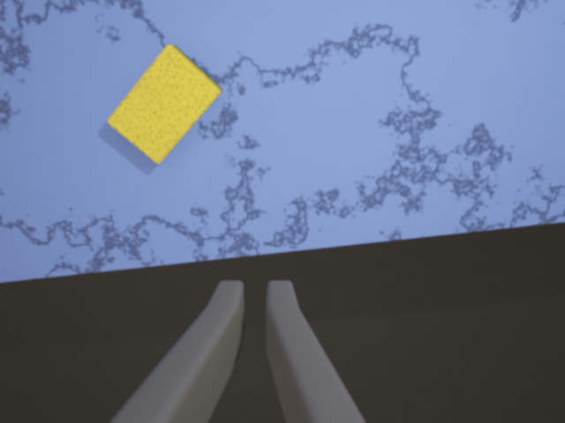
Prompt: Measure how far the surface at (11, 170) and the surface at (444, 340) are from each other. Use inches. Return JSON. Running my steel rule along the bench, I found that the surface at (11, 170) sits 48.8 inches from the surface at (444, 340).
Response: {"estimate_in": 48.8}

